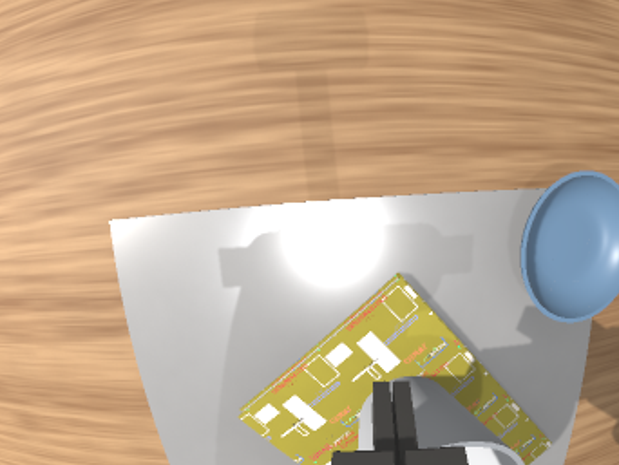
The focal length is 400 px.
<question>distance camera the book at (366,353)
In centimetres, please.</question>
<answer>22.7</answer>
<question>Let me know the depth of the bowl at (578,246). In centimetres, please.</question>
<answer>22.3</answer>
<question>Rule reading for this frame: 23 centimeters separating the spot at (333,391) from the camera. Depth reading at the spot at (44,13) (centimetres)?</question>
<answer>20.4</answer>
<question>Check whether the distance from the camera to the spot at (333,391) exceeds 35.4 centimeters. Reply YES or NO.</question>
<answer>NO</answer>
